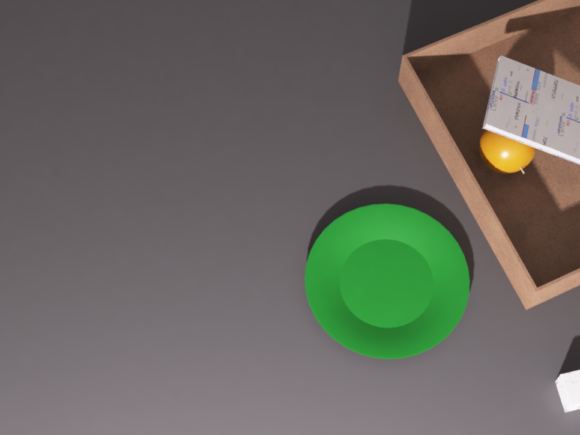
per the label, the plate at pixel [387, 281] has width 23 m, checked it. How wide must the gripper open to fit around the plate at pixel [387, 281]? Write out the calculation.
23 m can't be right, so I'll go by the picture.
Distance from the camera ≈ 179.9 cm
Edges: (330, 224), (444, 338)
Size in the image = √((444 − 330)² + (338 − 224)²) = 161 px
Focal length ≈ 1290 px
Real size = distance from the camera × size in the image / focal length = 179.9 × 161 / 1290 = 22.5 cm
